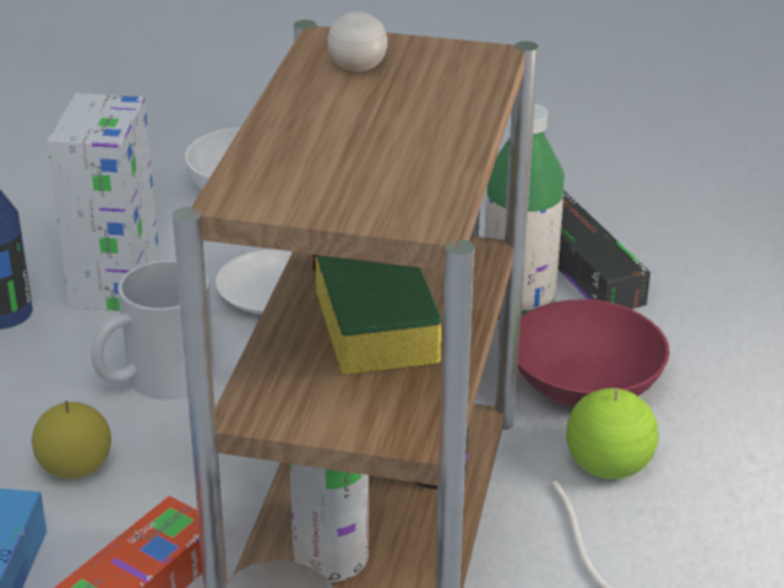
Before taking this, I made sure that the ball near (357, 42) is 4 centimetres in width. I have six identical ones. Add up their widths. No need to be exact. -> 24 centimetres
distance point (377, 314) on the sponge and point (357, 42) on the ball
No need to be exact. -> around 19 centimetres
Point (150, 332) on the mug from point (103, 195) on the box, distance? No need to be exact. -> around 15 centimetres
